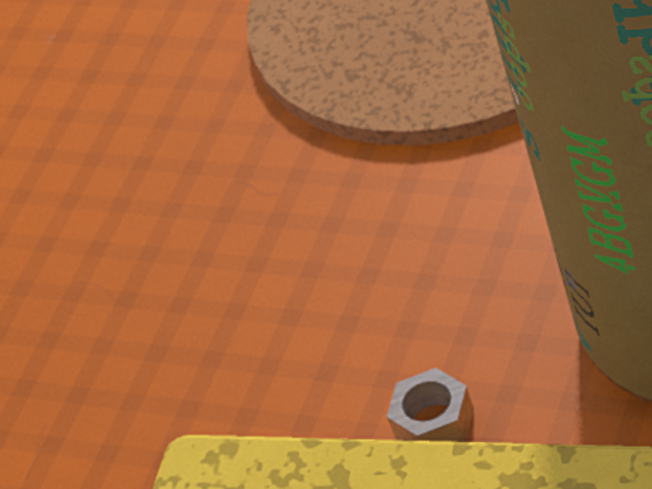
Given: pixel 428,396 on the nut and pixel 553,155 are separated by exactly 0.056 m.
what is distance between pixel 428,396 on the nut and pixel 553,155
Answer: 0.056 m
